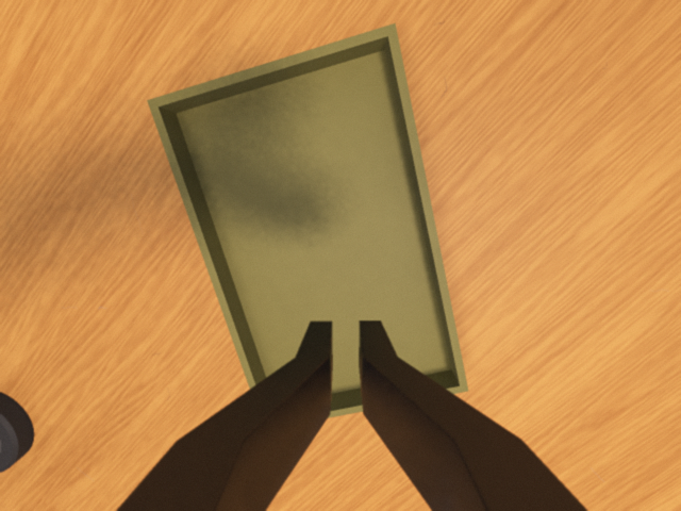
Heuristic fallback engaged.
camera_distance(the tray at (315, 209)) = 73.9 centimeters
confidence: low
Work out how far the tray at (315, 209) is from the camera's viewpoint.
about 28.1 centimeters
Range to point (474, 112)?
about 26.1 centimeters
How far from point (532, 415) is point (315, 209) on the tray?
about 28.1 centimeters
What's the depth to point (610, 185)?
about 26.9 centimeters
